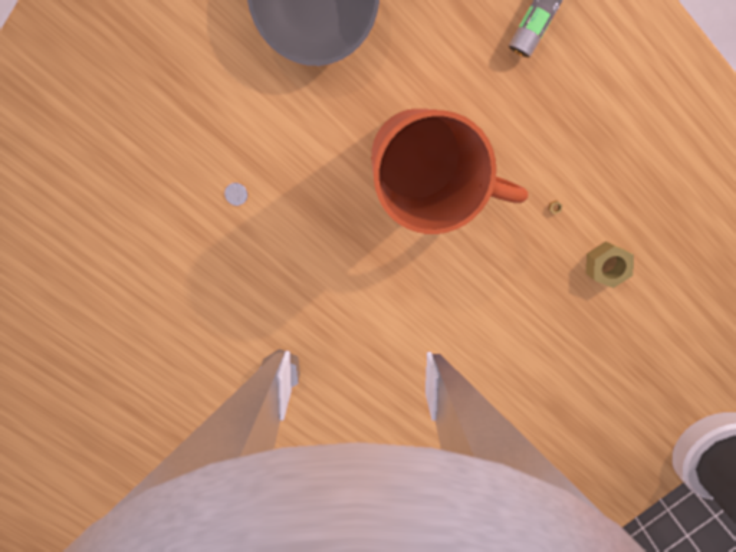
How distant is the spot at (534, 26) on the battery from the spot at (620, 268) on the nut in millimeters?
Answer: About 207 millimeters
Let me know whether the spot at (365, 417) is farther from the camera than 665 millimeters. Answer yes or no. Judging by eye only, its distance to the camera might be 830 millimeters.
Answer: No
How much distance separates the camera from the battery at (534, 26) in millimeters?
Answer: About 349 millimeters
